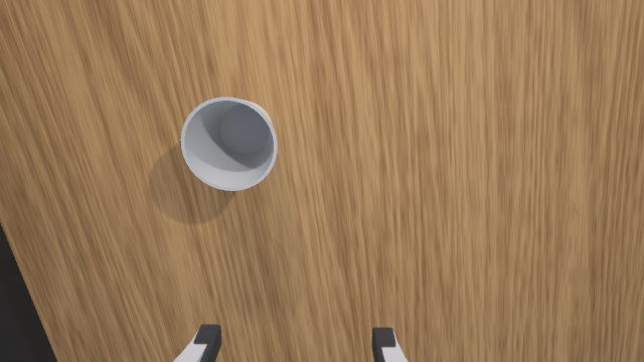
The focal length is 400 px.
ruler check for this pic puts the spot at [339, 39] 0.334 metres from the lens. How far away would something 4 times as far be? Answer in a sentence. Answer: Going by the figure you gave, it's 1.336 metres.
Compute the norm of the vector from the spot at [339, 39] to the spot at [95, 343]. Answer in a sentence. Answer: In the real scene, the spot at [339, 39] and the spot at [95, 343] are separated by 0.392 metres, point to point.
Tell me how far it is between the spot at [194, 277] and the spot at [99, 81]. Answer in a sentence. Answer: The 3D distance between the spot at [194, 277] and the spot at [99, 81] comes to 0.199 metres.
